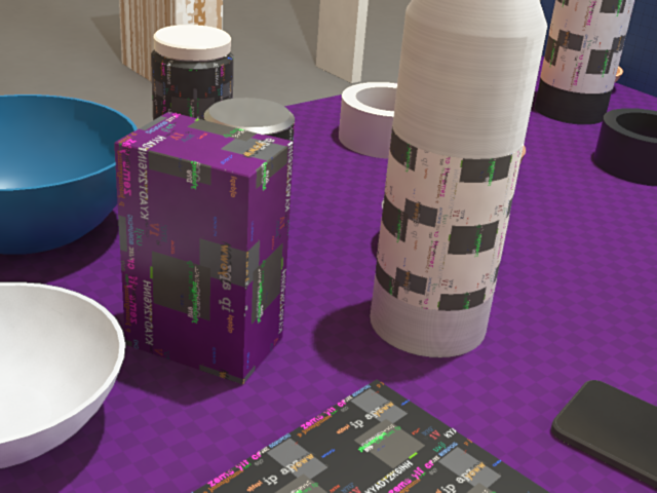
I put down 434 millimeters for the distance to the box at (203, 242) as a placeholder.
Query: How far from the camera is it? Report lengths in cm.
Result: Roughly 53.3 centimetres.
